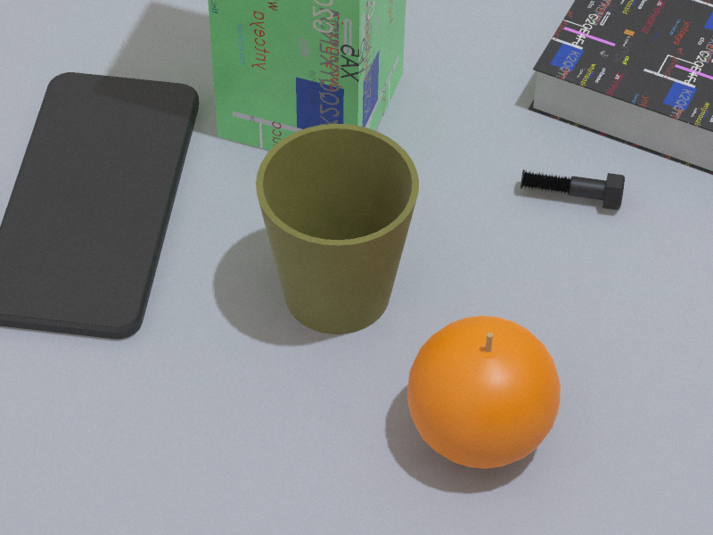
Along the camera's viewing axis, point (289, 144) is 81.2 cm out.
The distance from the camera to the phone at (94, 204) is 87.7 cm.
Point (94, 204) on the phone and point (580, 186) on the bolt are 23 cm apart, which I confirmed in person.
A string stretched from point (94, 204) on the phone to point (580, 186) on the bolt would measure 23 cm.
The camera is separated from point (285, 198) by 81.3 cm.
